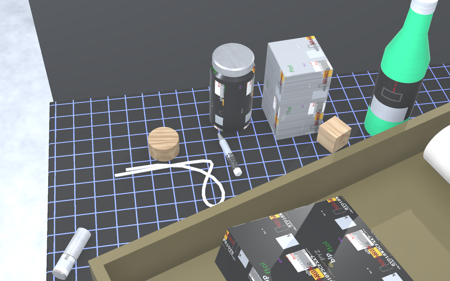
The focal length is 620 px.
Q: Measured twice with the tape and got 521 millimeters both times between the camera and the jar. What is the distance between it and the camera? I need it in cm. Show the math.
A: Distance ≈ 52.1 cm (from the question)
Answer: 52.1 cm
